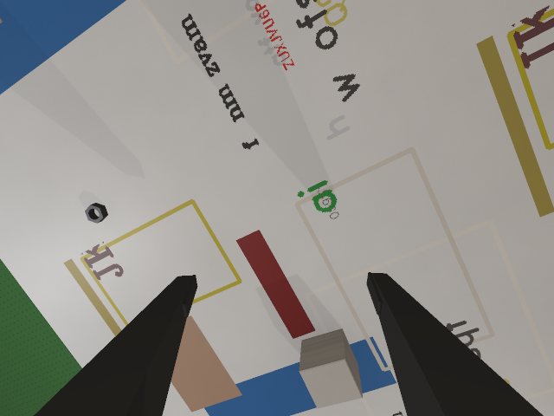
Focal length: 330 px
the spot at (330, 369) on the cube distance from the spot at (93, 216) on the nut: 154 millimetres
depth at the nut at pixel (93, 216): 188 millimetres
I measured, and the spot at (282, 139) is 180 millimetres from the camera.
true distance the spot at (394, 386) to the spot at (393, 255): 93 millimetres
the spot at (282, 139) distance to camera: 180 millimetres
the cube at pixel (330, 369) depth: 184 millimetres
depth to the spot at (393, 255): 190 millimetres
